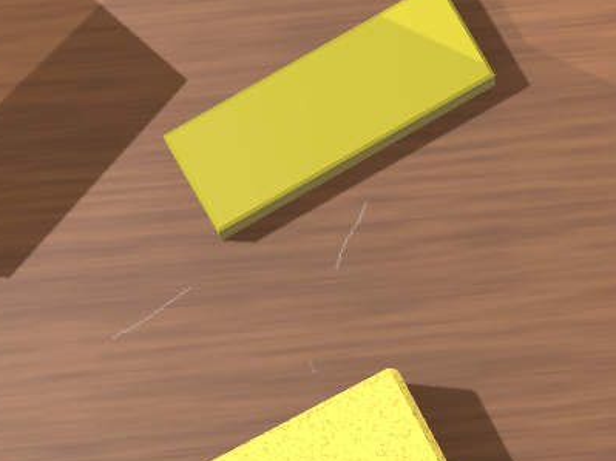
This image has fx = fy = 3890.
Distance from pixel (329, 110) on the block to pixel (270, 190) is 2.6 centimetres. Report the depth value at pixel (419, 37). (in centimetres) ~101.4 cm.
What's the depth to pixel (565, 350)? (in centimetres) ~101.6 cm.
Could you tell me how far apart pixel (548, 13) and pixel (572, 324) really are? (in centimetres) ~8.4 cm.
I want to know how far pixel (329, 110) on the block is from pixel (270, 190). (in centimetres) 2.6 cm.
